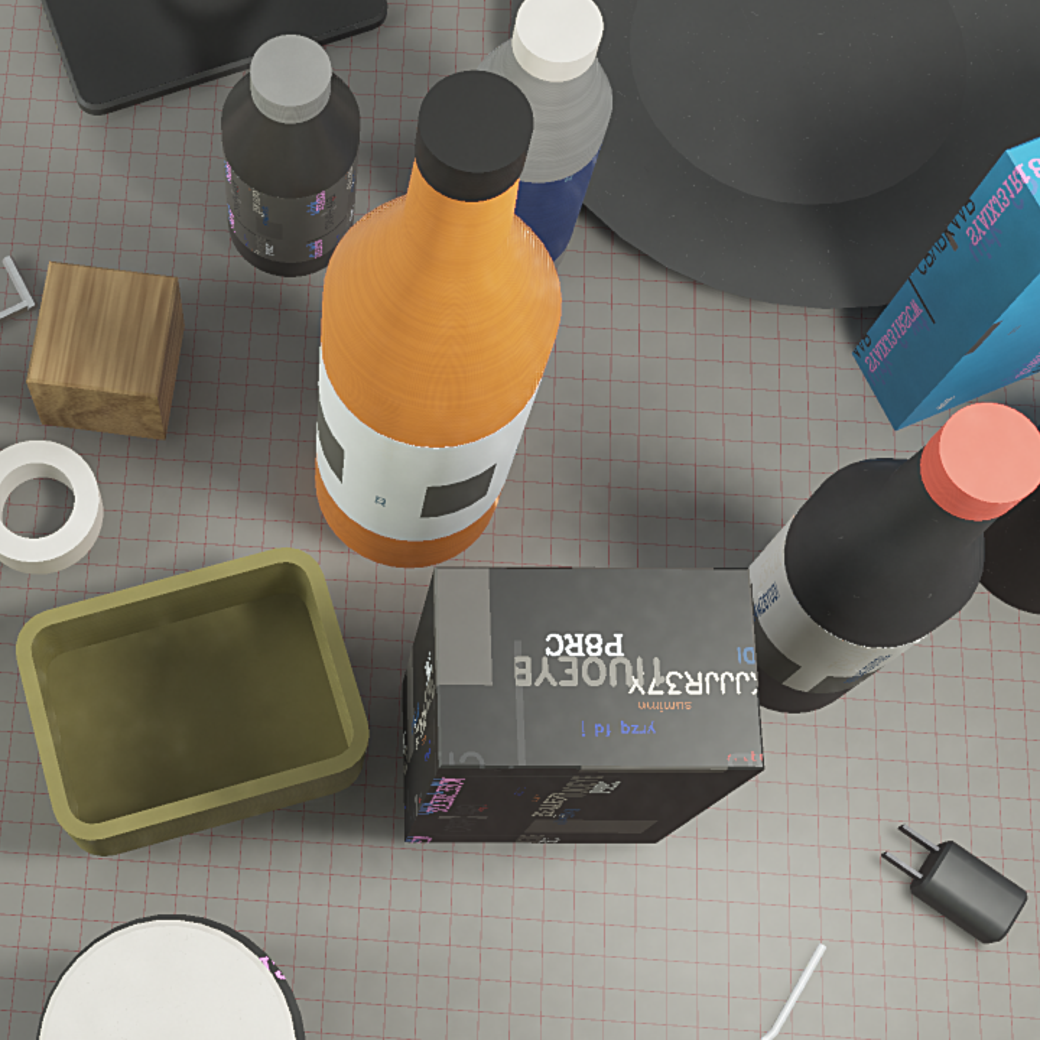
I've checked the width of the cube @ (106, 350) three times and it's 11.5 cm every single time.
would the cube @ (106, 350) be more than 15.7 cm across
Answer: Nope.
